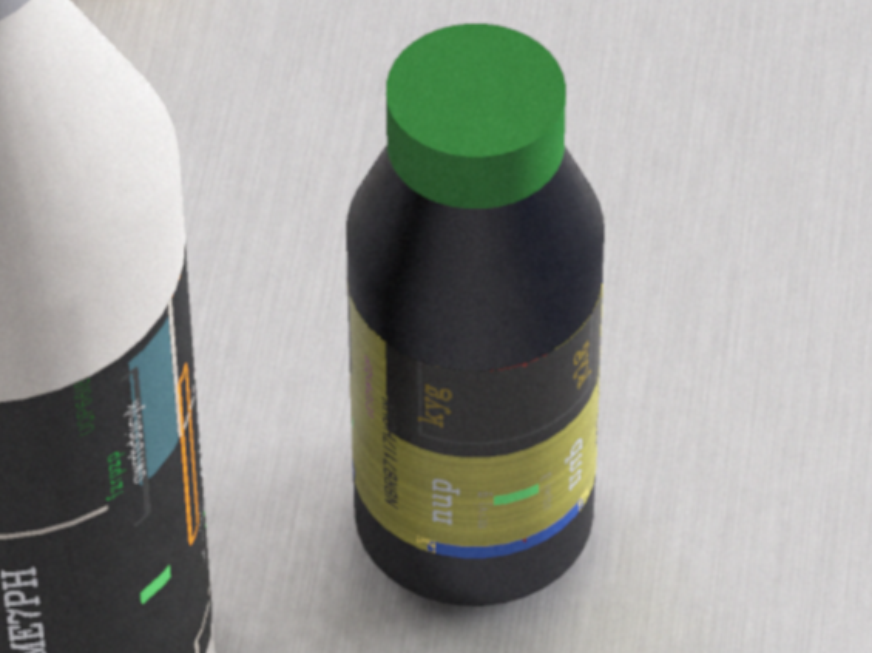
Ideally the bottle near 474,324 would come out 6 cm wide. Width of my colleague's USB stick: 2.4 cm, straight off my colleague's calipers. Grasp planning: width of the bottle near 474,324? Around 4.4 cm, I'd say.
